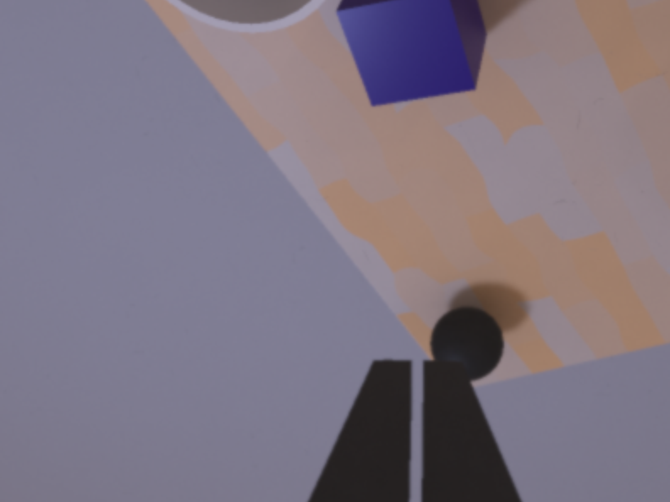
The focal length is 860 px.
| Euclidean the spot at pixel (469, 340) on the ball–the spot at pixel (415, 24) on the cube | 19 centimetres |
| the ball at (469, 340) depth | 45 centimetres |
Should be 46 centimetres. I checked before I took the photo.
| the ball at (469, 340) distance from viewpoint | 46 centimetres |
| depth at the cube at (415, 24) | 32 centimetres |
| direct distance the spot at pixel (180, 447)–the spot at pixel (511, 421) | 77 centimetres |
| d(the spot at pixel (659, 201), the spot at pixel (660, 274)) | 5 centimetres |
